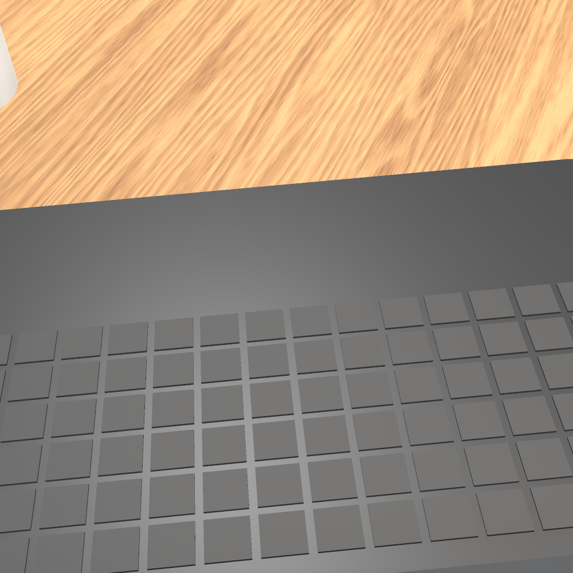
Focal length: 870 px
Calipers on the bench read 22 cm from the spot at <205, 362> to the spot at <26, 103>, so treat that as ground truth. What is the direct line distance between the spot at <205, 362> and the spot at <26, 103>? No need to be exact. 22 cm
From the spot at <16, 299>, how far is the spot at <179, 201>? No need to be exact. Approximately 8 cm
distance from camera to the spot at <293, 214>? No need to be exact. Approximately 37 cm
